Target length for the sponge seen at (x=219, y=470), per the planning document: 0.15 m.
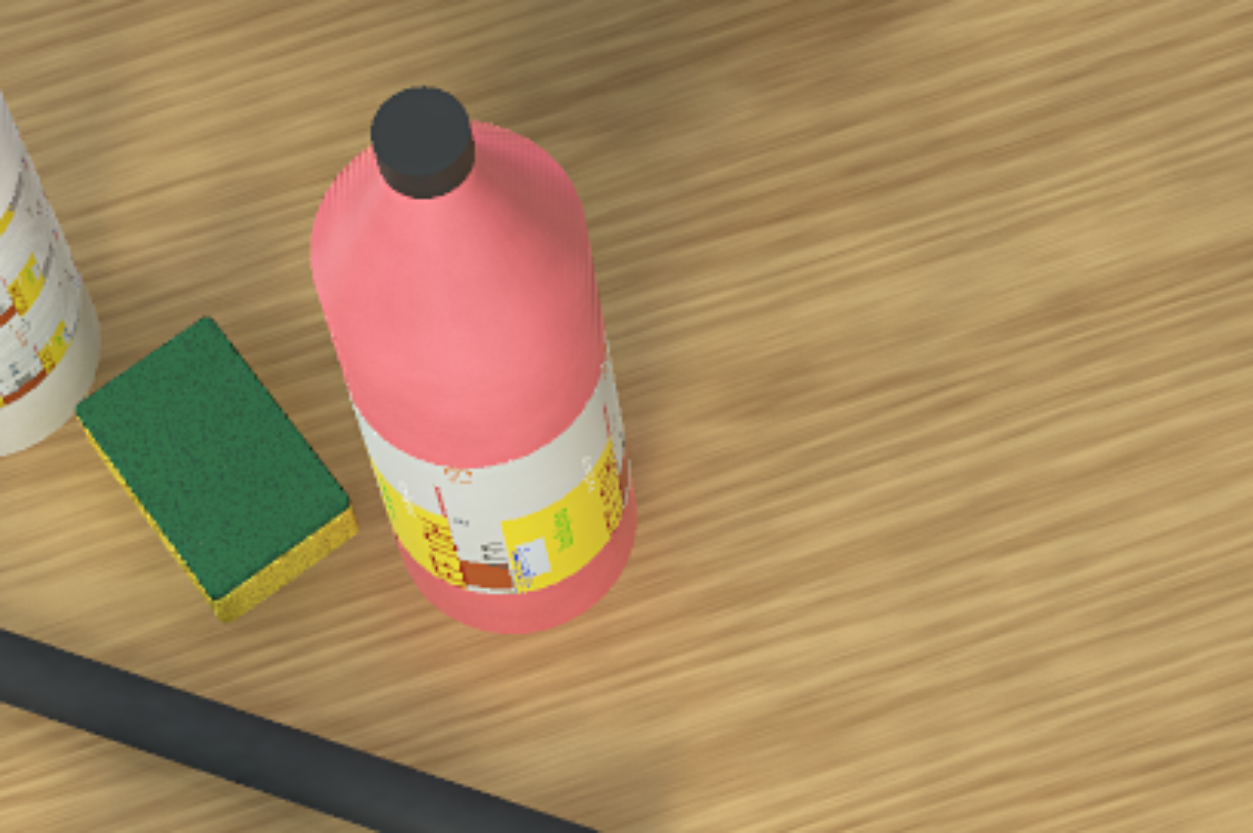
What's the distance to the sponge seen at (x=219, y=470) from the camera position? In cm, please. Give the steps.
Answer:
Physical span ≈ 9.8 cm
Endpoints: (140, 361), (296, 574)
Span in pixels = √((296 - 140)² + (574 - 361)²) = 264 px
Focal length ≈ 4130 px
Depth = focal length × physical span / span in pixels = 4130 × 9.8 / 264 = 153.3 cm
